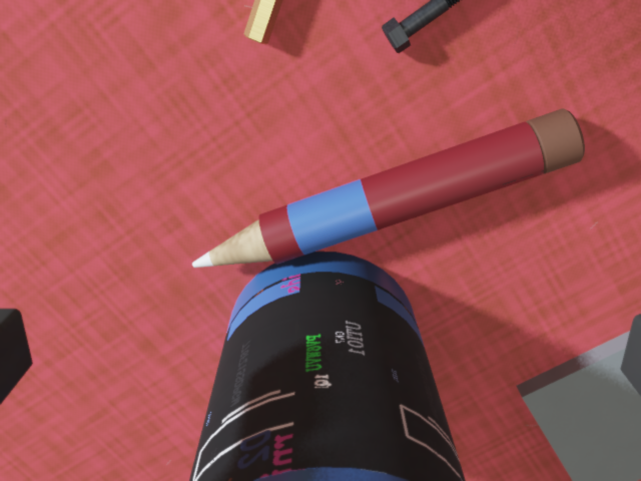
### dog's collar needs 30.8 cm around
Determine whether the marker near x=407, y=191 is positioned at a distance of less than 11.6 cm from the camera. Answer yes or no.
No.

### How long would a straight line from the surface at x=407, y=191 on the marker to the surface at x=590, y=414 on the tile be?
Looks like 11.5 cm.

